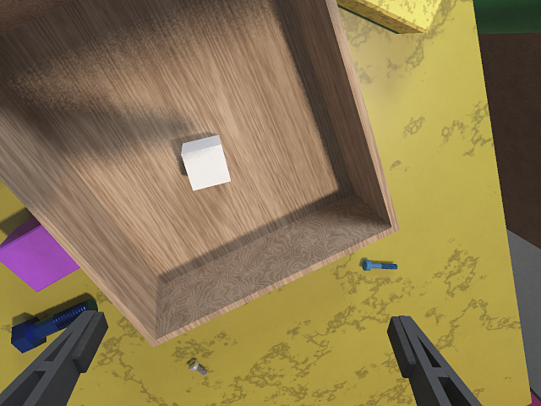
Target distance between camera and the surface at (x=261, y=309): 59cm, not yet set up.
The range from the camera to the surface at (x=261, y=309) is 36cm.
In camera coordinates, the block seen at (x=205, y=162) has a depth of 25cm.
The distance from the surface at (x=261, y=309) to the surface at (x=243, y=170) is 16cm.
